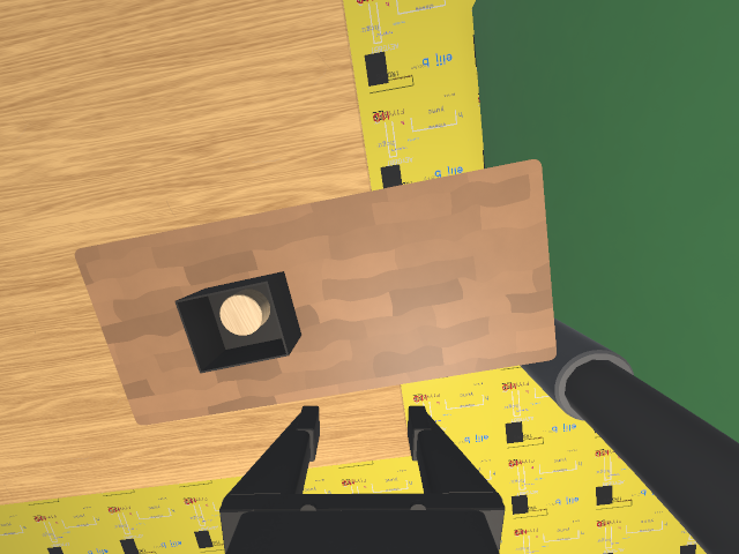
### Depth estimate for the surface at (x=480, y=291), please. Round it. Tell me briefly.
That's 35 centimetres.

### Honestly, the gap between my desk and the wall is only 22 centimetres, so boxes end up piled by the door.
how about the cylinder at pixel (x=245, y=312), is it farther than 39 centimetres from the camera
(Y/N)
N

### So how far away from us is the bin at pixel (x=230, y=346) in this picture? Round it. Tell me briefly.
The camera is 37 centimetres from the bin at pixel (x=230, y=346).

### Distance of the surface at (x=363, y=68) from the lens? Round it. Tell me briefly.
Roughly 90 centimetres.

